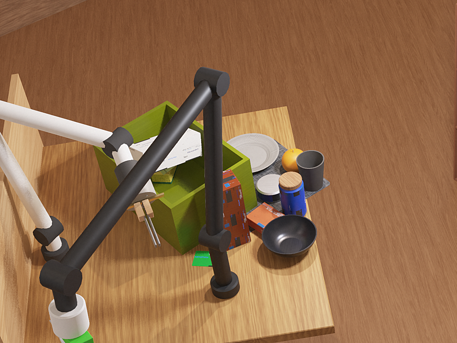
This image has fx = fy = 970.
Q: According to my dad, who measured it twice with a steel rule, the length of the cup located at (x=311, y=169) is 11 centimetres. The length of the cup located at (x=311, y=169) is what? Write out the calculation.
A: Actual size = 11.0 cm (as stated)
Answer: 11.0 cm
